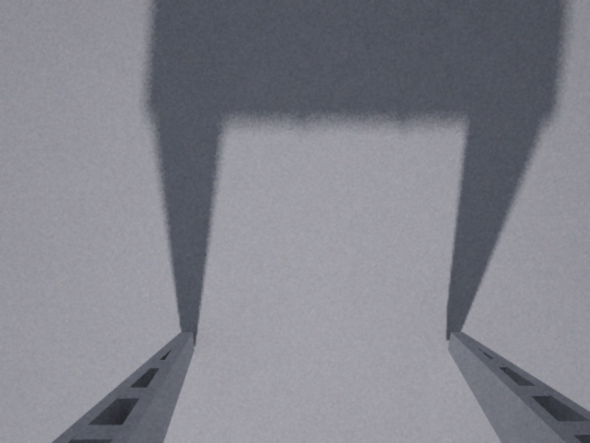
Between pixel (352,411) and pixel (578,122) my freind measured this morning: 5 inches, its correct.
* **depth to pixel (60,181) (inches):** 4
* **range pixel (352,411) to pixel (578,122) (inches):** 5
